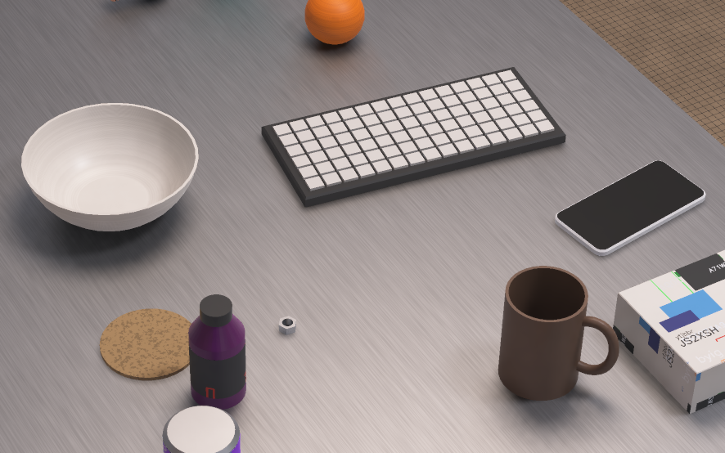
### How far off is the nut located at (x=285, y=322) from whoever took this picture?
About 2.11 m.

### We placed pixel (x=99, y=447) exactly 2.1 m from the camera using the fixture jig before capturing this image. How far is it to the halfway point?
1.05 m.

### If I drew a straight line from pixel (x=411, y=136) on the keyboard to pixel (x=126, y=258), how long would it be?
About 0.36 m.

